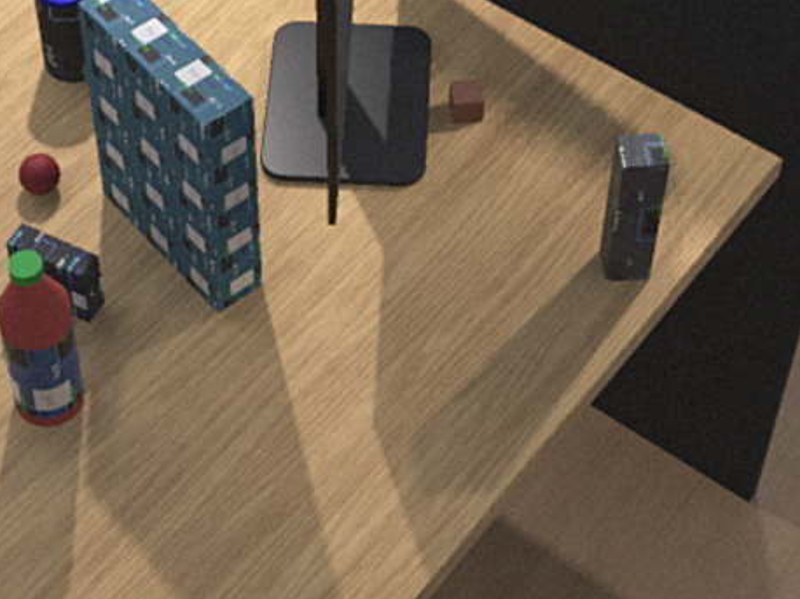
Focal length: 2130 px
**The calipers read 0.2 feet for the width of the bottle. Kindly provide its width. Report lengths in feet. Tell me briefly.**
The stated value is 0.2 feet.

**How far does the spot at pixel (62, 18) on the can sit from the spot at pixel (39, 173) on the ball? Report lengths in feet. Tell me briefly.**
I get 0.5 feet.

